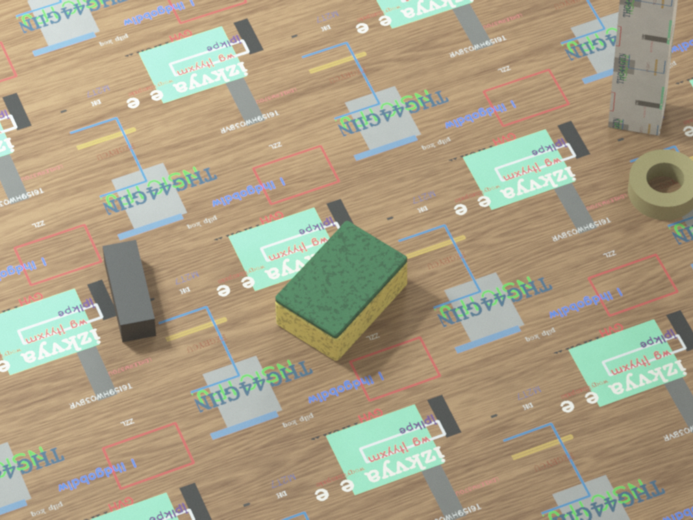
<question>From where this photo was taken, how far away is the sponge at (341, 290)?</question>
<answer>2.67 m.</answer>
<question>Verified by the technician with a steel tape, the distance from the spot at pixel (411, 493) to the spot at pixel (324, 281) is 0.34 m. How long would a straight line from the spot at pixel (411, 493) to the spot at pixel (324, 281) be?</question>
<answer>0.34 m.</answer>
